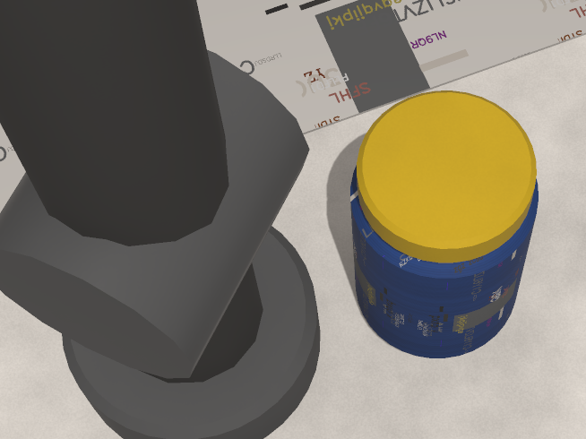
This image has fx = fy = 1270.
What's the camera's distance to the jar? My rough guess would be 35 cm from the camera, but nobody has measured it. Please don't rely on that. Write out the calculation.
Actual span: about 6.2 cm
Edge pixels: (352, 224), (533, 224)
Span in the image = 533 - 352 = 181 px
Depth = focal length * actual span / span in the image = 1270 * 6.2 / 181 = 43.5 cm
